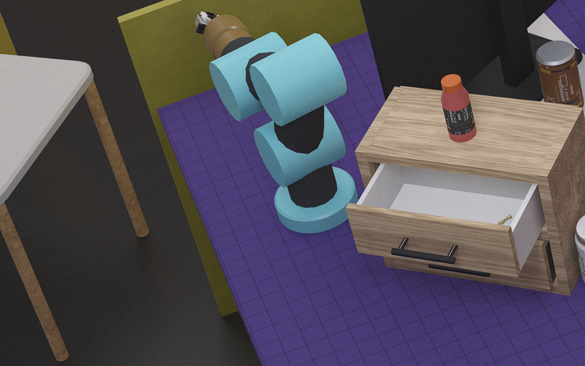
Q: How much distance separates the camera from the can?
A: Roughly 3.42 metres from the viewpoint.
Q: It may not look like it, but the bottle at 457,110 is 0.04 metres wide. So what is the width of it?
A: The answer is 0.04 metres.
